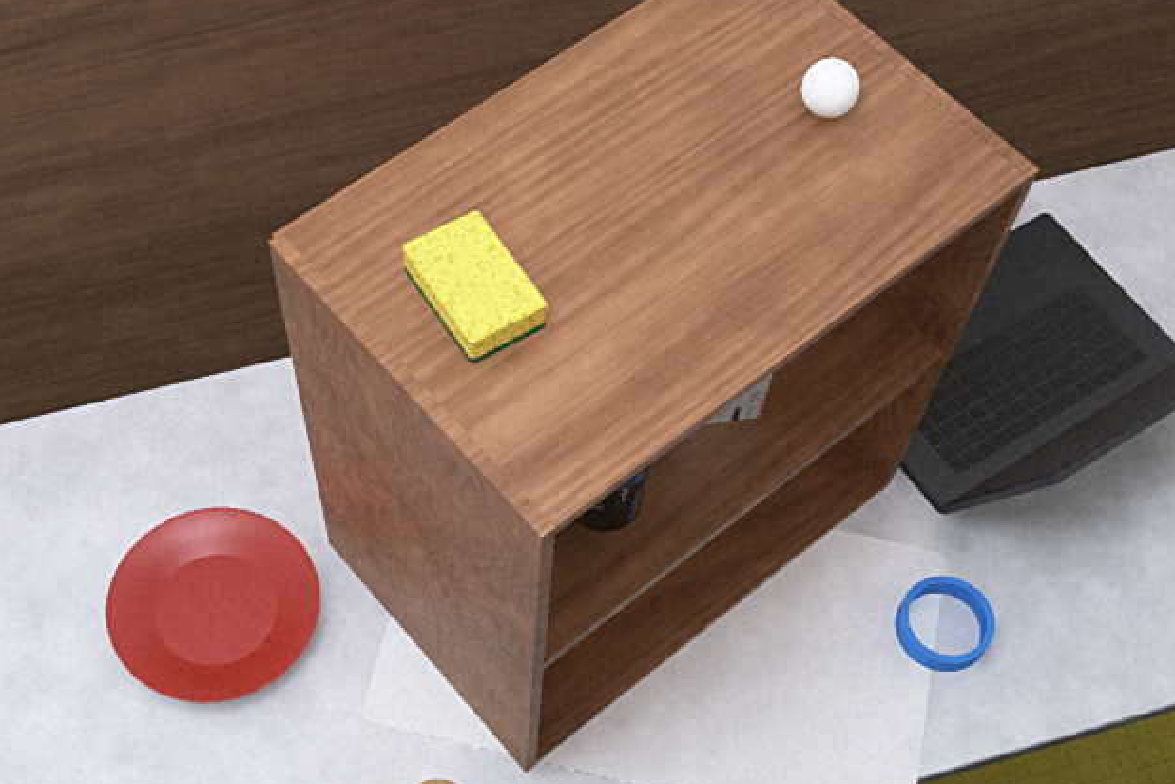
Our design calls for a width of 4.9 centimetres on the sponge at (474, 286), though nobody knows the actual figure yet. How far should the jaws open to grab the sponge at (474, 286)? Approx. 6.6 centimetres
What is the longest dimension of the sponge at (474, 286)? Approx. 10 centimetres
